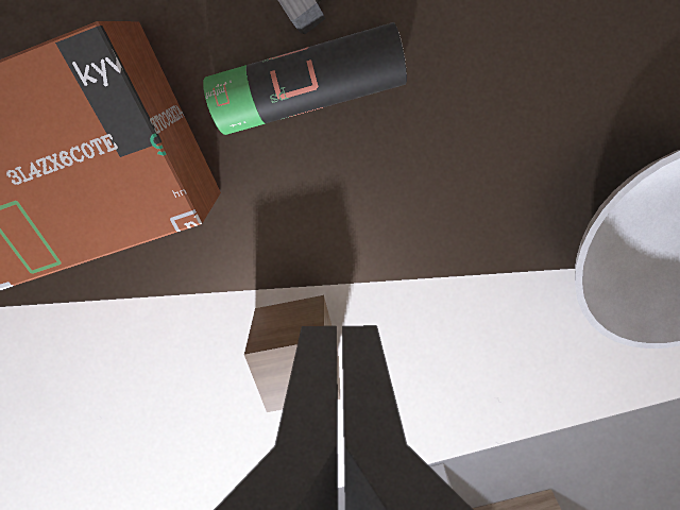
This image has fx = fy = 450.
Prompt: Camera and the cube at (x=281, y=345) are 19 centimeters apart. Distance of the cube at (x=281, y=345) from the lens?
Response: 19 centimeters

